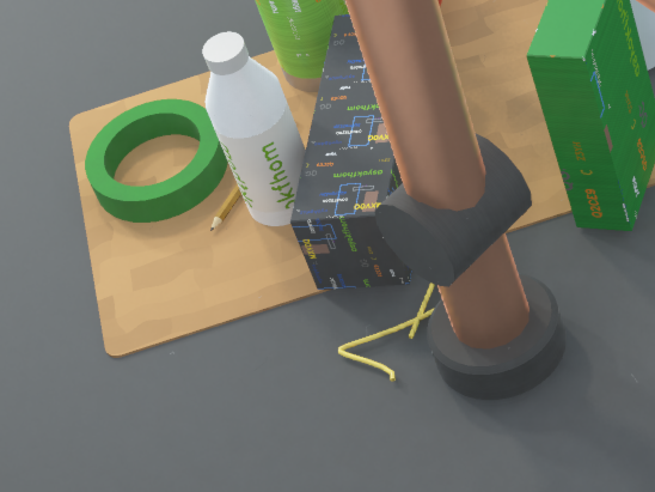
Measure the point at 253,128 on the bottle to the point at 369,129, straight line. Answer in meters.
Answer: About 0.08 metres.
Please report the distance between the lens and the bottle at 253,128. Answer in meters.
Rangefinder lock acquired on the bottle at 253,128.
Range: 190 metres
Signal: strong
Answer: I think there's been a mix-up: it looks like 1.95 metres, not 190 metres.
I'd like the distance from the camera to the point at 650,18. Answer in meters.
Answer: About 1.99 metres.
